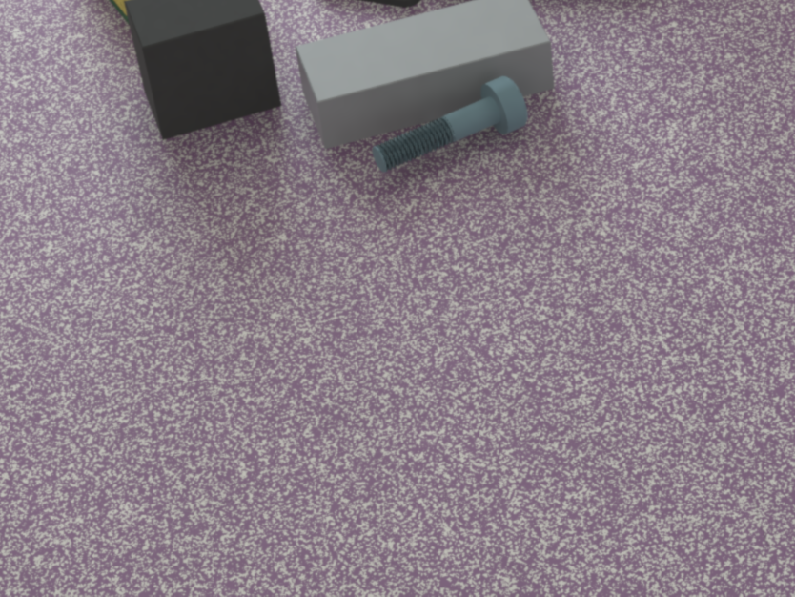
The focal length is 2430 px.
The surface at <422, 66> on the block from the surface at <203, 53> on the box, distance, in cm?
~12 cm
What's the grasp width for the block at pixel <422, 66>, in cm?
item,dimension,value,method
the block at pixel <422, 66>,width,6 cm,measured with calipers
6 cm
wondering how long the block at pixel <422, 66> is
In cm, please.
~14 cm
